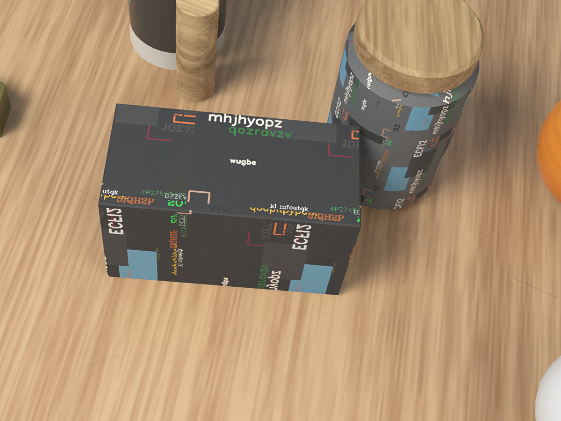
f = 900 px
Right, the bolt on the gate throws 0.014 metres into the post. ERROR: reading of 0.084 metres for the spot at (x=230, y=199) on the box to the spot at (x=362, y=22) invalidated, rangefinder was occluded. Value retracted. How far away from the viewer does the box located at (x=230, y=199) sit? 0.42 metres
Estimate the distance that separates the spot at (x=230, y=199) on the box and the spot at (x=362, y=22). 0.105 metres
